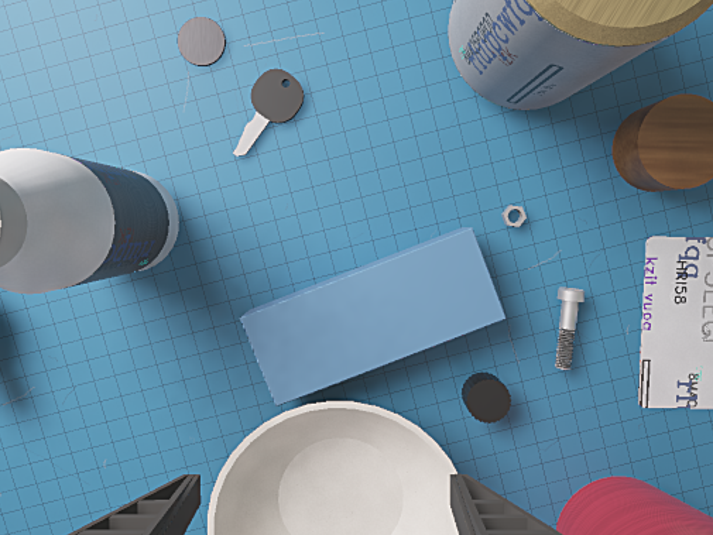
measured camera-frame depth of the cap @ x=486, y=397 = 27.8 cm
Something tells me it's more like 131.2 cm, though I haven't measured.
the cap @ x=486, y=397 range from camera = 27.8 cm
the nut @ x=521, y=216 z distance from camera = 28.1 cm
